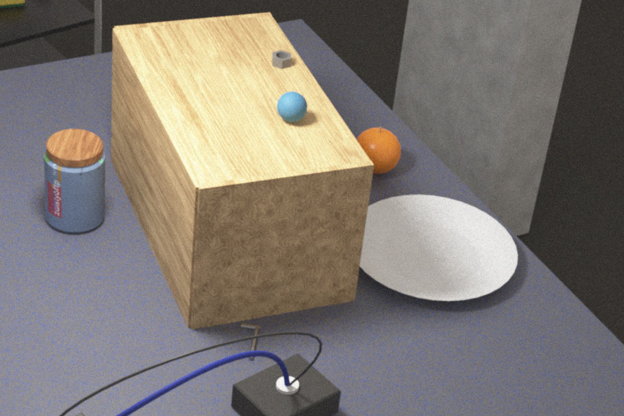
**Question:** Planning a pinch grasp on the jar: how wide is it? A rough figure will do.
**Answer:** 8 cm.

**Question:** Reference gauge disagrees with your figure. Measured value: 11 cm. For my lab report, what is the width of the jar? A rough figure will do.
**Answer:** 11 cm.

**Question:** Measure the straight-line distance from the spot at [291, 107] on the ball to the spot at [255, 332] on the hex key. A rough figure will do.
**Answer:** 41 cm.

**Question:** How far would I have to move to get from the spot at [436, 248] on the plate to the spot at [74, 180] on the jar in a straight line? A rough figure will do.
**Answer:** 72 cm.

